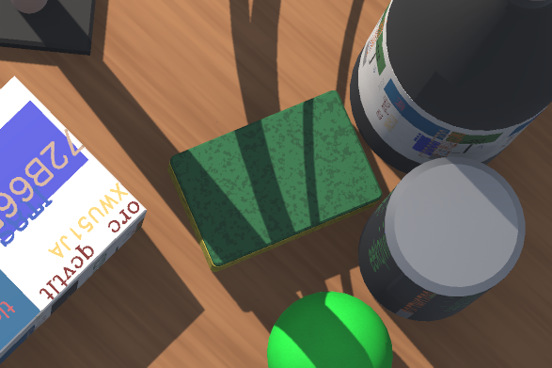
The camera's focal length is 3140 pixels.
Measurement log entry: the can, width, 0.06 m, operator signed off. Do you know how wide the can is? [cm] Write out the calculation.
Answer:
Physical span = 6.0 cm (your figure)
No estimate is needed, so the answer is 6.0 cm.
